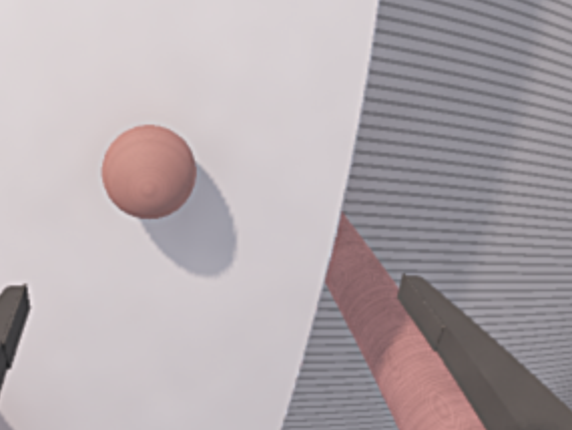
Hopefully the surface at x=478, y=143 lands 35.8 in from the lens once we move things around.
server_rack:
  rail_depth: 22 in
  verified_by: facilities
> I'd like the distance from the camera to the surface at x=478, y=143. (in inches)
45.3 in.
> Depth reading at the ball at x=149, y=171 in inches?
7.7 in.
